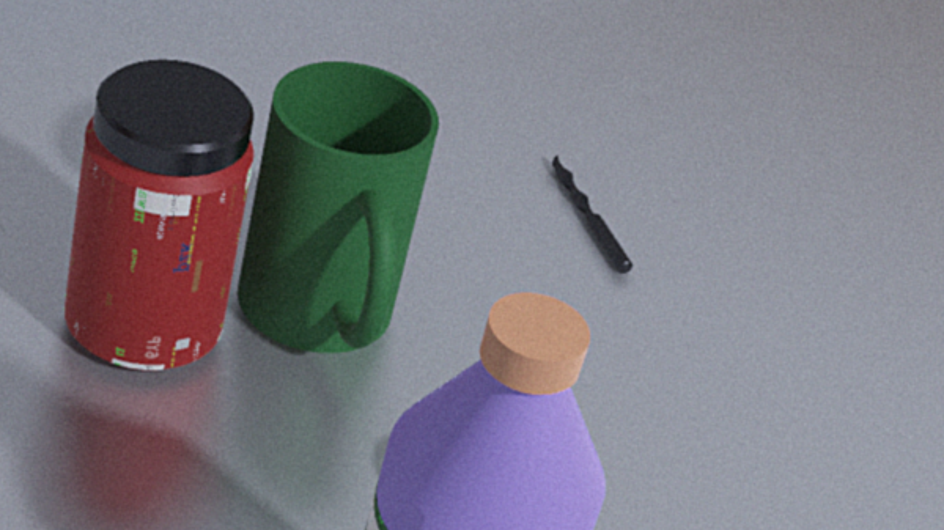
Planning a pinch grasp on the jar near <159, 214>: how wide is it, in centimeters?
6.4 cm

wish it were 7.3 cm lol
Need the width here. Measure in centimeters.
6.4 cm

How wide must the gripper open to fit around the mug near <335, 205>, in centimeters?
6.5 cm

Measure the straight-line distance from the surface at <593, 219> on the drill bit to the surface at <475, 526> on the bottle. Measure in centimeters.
36.9 cm

